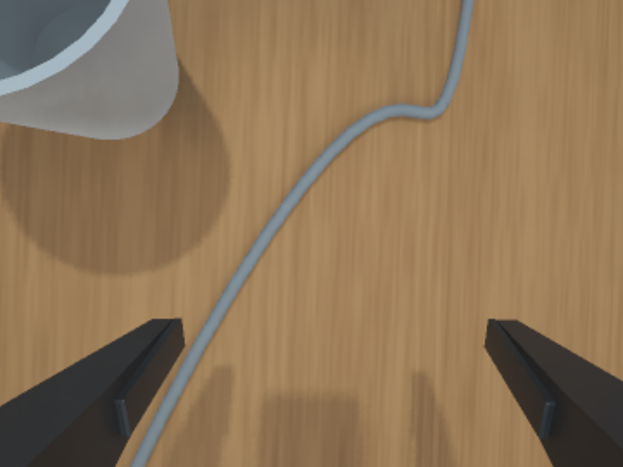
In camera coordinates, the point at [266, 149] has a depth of 7.8in.
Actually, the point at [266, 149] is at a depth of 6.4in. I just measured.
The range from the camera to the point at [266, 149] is 6.4in.
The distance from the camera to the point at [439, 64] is 6.7in.
